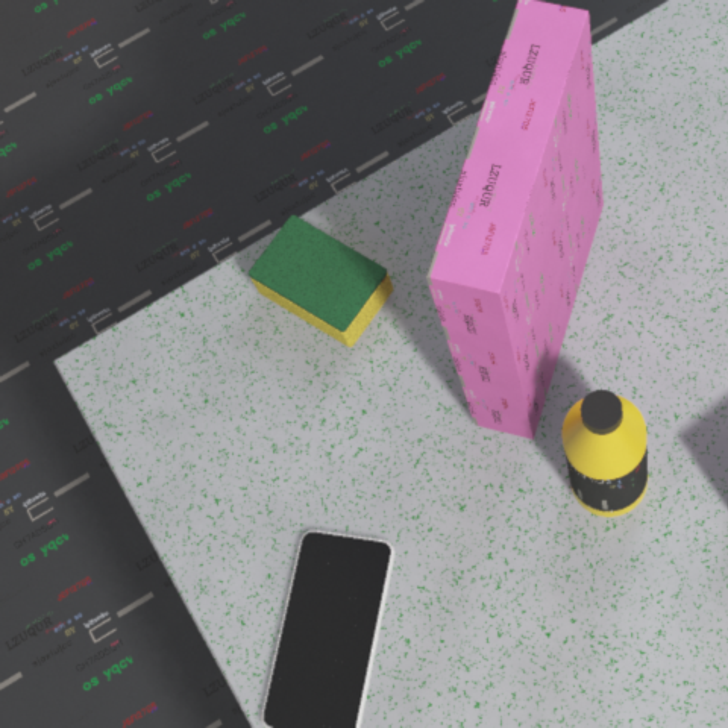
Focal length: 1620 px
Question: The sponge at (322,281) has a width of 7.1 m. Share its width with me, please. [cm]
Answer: It looks closer to 7.1 cm, so I'd double-check that 7.1 m.

